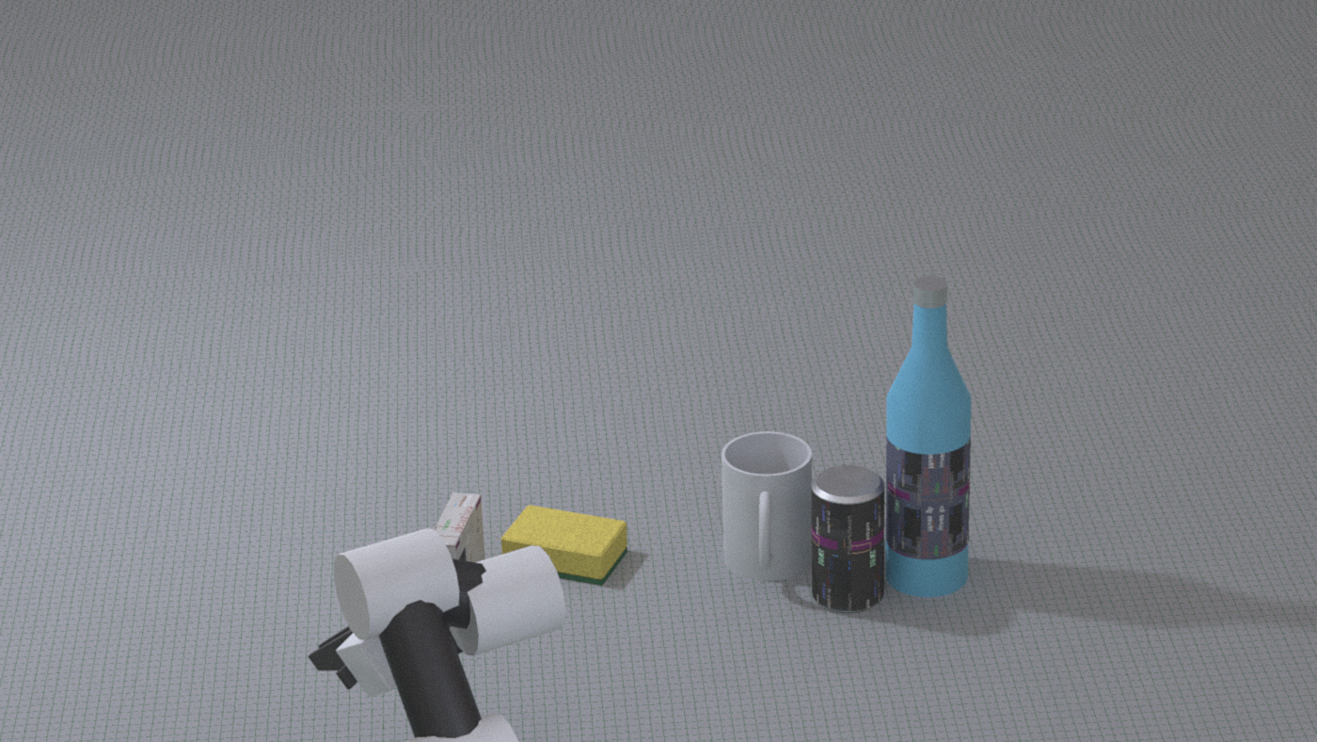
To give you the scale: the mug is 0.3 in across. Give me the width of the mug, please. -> I think there's been a mix-up: it looks like 0.3 ft, not 0.3 in.
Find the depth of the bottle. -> approx. 9.2 ft
